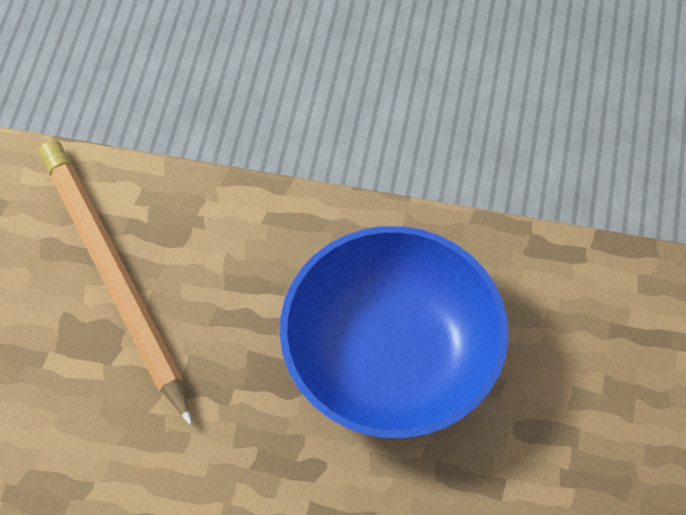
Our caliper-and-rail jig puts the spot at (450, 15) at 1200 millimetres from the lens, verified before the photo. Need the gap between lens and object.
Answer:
The depth is 1200 millimetres.
